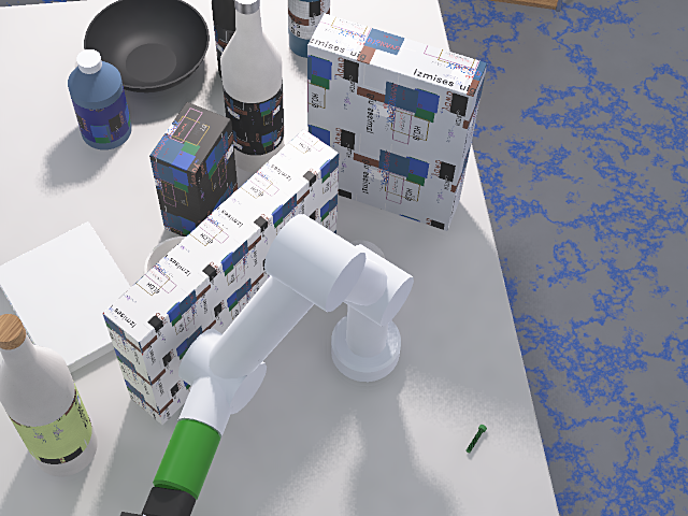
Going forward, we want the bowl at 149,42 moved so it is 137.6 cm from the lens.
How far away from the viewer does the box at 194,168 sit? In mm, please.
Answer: 1347
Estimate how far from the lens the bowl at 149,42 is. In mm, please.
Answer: 1655
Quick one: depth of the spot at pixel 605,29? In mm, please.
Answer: 2727
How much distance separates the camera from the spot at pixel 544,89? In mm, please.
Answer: 2627
